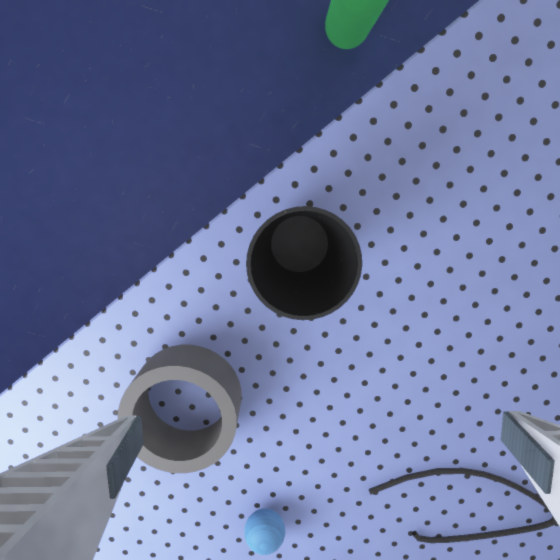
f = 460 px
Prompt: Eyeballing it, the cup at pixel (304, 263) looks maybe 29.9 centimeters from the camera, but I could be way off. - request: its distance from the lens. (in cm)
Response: 39.9

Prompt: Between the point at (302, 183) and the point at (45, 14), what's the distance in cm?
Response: 85.9

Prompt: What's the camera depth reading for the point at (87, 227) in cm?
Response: 102.4

